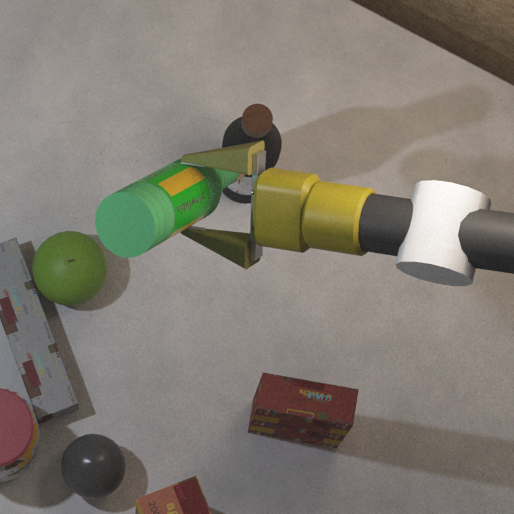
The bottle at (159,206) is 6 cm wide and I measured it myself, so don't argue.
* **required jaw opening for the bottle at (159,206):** 6 cm
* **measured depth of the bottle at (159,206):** 205 cm
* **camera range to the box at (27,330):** 241 cm
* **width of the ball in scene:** 7 cm
